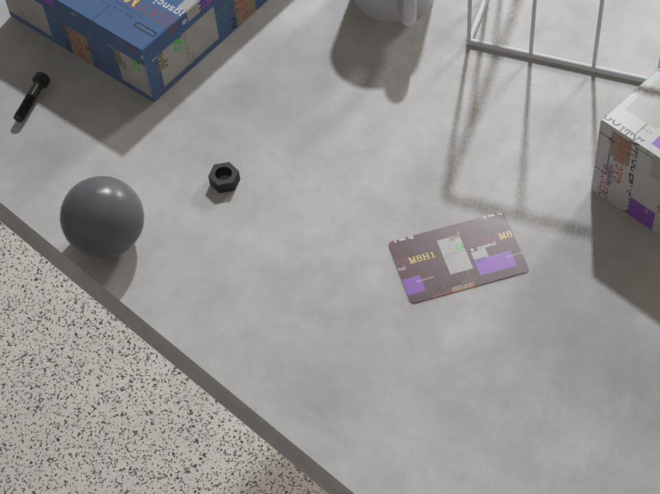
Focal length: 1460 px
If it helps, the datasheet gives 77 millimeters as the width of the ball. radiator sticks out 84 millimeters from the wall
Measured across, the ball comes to 77 millimeters.
